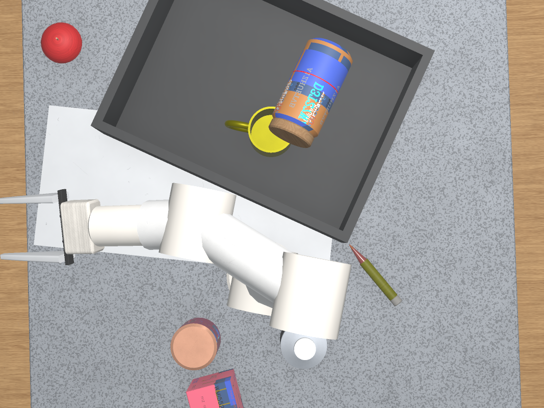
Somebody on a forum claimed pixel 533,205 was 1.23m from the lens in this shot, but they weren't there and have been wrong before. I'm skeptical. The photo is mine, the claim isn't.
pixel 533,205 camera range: 2.54m
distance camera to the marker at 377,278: 1.62m
